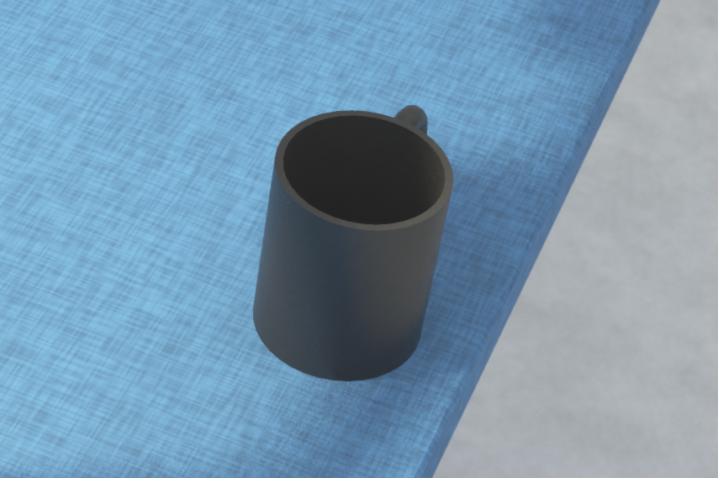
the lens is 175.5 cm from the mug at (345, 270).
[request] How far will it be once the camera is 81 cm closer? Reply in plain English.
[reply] Going by the figure you gave, it's 94.5 cm.
